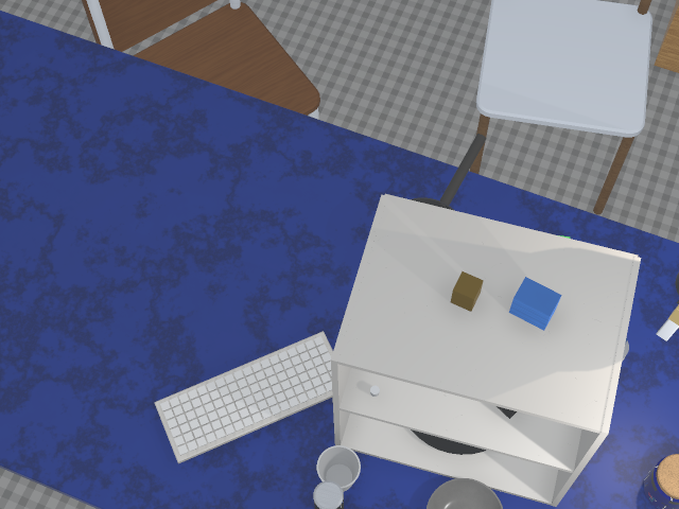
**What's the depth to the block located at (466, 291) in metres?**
1.7 metres

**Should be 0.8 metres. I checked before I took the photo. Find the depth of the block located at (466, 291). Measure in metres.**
0.8 metres

